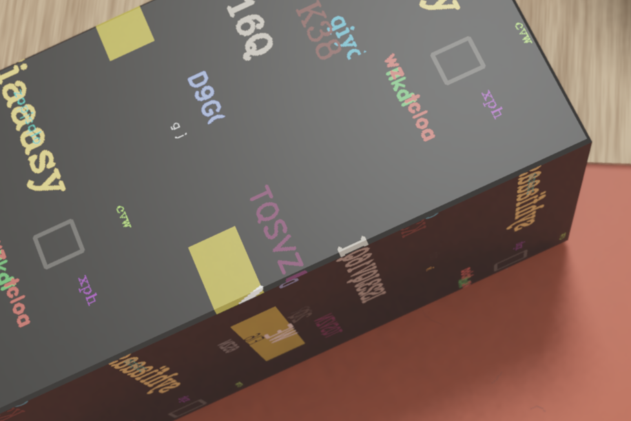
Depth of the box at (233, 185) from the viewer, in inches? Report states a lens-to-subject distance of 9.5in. 9.5
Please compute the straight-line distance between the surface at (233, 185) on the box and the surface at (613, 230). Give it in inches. 4.4
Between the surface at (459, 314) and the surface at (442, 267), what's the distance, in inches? 1.3
